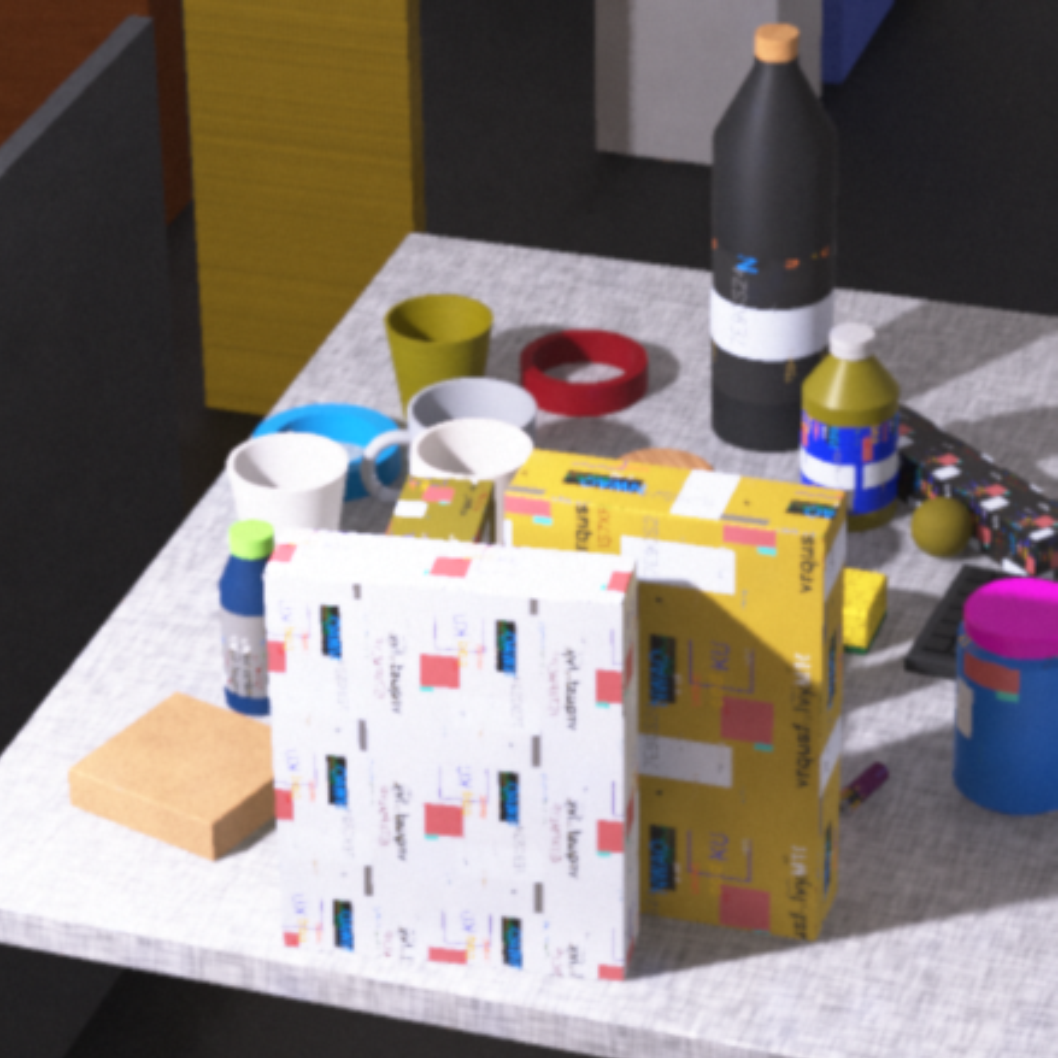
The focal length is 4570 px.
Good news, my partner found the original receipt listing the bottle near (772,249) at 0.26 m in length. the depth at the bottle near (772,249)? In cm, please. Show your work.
Real size = 26.0 cm, as given
Endpoints: (769, 452), (778, 25)
Apparent size = sqrt((778 - 769)^2 + (452 - 25)^2) = 427 px
Depth = focal length * real size / apparent size = 4570 * 26.0 / 427 = 278.3 cm
